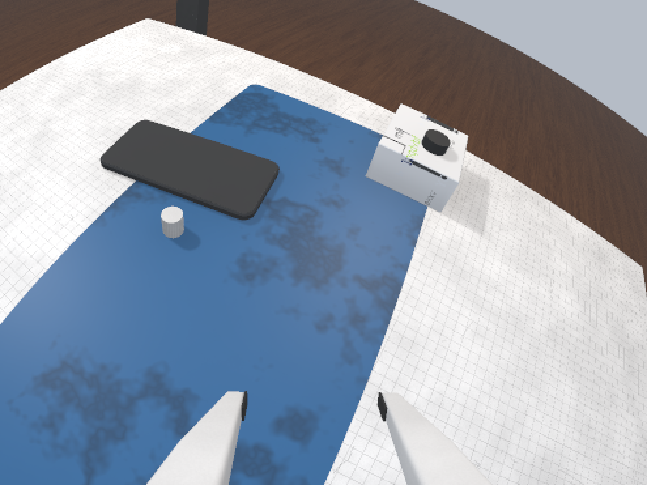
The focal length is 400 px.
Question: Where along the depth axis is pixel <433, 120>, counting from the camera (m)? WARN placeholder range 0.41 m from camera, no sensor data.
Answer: 0.418 m

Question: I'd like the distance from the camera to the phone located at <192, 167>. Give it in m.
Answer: 0.339 m

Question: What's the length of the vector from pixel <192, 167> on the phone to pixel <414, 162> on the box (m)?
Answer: 0.203 m

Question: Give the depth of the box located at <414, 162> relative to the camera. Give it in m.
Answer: 0.362 m

